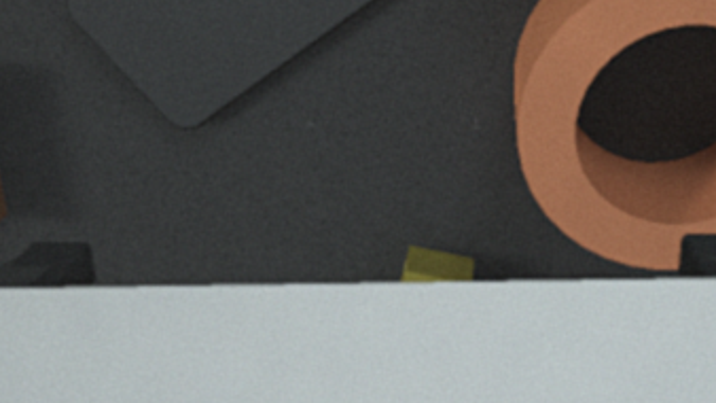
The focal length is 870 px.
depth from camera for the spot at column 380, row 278 15.4 inches
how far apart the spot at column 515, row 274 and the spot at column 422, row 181 2.4 inches
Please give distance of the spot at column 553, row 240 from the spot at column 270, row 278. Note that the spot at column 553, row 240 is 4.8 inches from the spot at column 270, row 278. 4.8 inches
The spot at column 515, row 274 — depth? 14.4 inches
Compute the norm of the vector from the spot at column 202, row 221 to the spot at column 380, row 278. 3 inches
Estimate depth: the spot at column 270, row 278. 15.1 inches
